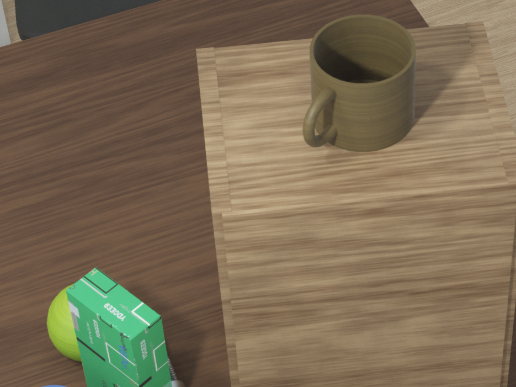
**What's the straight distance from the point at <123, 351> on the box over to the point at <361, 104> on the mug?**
About 0.35 m

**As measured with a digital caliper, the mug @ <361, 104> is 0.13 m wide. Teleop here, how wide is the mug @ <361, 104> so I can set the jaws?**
0.13 m

